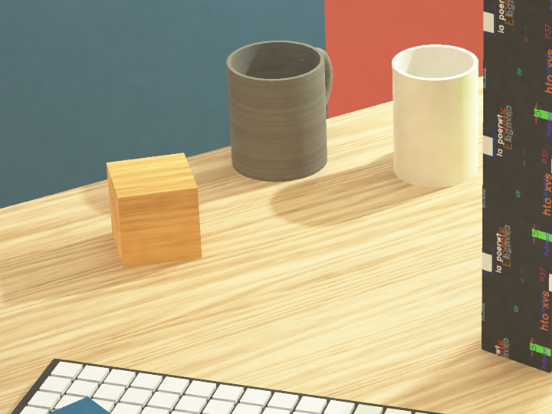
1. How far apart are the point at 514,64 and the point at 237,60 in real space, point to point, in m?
I get 0.41 meters.
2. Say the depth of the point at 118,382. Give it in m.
That's 1.5 meters.
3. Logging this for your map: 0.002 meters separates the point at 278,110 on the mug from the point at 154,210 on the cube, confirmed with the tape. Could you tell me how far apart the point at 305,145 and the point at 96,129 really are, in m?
Around 0.43 meters.
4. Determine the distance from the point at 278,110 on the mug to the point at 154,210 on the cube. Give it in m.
0.002 meters can't be right. It looks like about 0.16 meters.
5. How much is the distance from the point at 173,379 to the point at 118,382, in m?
The distance is about 0.04 meters.
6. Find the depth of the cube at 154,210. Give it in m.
Somewhere near 1.65 meters.
